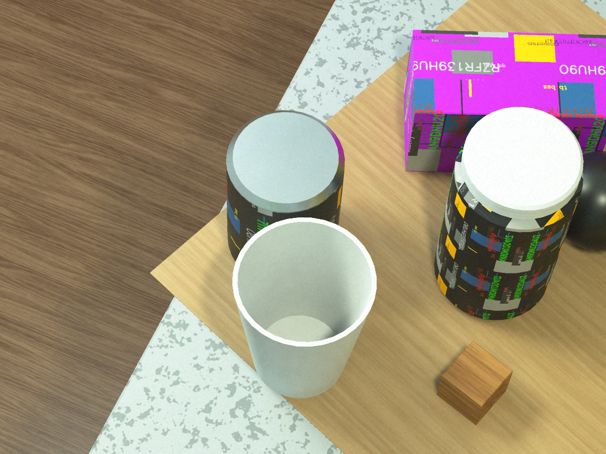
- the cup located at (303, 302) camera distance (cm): 110.7
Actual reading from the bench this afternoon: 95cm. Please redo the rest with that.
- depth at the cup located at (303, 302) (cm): 95
